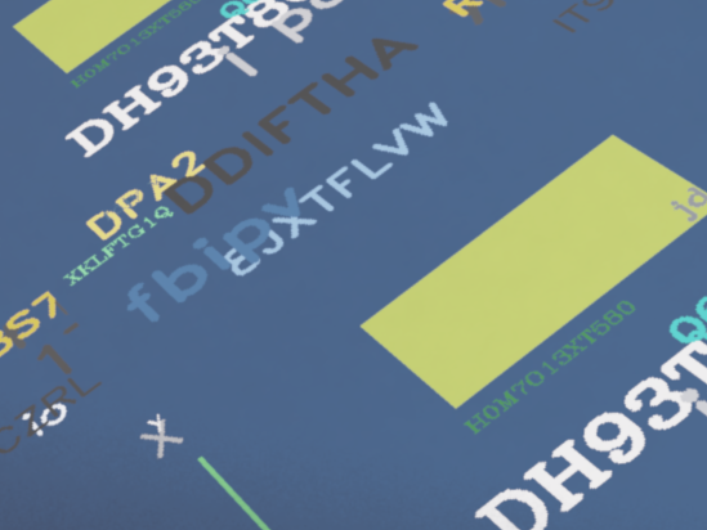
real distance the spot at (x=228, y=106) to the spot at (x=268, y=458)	6 cm.
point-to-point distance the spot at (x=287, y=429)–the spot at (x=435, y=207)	3.3 cm.
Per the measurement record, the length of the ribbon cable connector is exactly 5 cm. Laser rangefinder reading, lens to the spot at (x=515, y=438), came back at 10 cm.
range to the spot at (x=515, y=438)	10 cm.
